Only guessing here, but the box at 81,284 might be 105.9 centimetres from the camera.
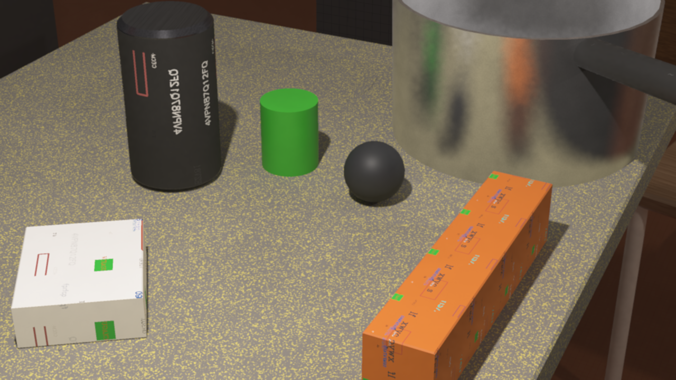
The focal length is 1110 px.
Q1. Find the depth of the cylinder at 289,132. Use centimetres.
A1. Approximately 79.8 centimetres

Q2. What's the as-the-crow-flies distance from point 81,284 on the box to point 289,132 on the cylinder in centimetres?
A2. Approximately 21.6 centimetres

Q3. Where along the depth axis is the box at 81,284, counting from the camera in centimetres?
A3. Approximately 64 centimetres

